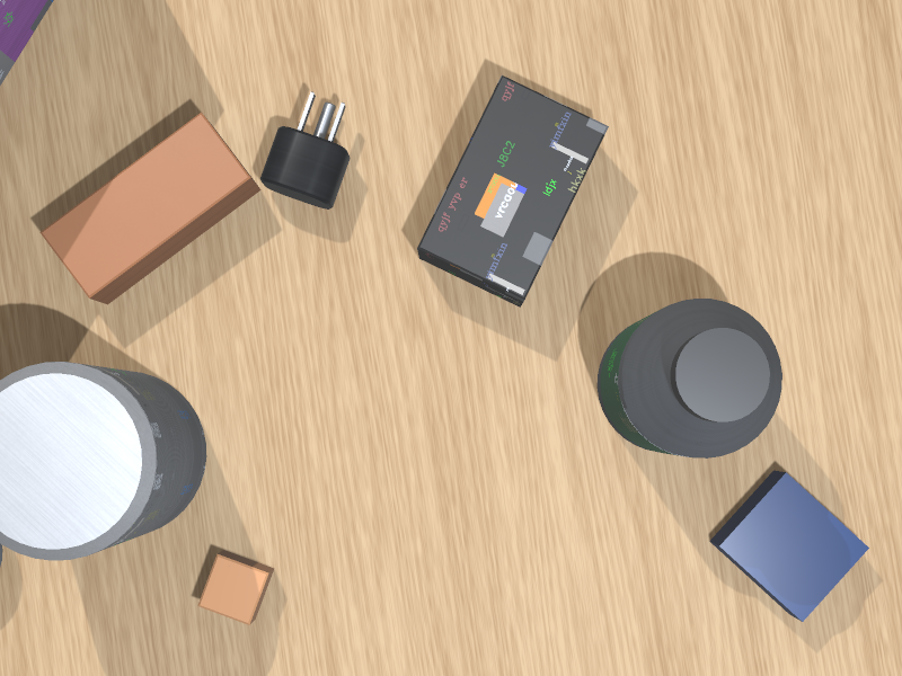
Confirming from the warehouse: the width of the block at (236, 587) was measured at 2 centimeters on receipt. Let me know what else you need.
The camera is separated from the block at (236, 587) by 58 centimeters.
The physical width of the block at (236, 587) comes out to 2 centimeters.
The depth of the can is 49 centimeters.
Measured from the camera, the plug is 58 centimeters away.
